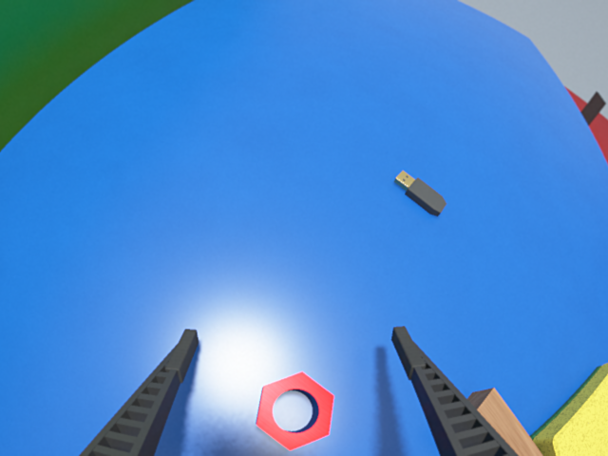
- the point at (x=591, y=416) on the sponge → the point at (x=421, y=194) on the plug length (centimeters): 20
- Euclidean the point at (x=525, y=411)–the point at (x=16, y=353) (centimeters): 31
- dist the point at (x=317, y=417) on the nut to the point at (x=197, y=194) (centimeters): 15
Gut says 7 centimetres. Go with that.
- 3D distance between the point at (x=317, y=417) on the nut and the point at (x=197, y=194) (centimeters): 15
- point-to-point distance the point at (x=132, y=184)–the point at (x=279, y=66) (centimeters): 19
